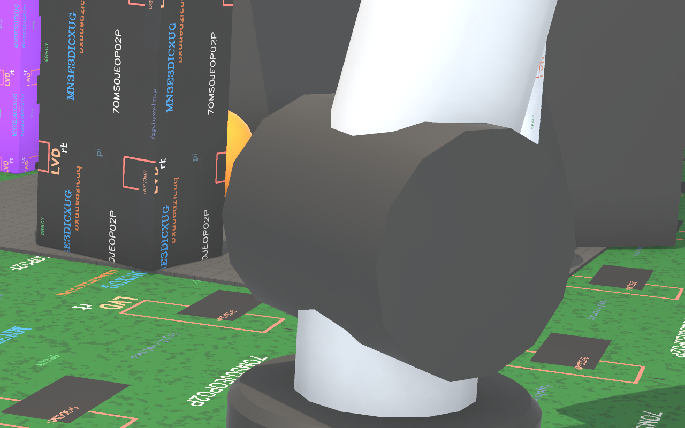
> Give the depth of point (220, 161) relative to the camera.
roughly 94.7cm
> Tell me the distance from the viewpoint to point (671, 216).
roughly 106.4cm
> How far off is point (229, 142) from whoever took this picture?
roughly 110.5cm
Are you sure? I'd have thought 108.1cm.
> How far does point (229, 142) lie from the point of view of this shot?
roughly 110.5cm
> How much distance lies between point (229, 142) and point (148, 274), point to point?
roughly 21cm
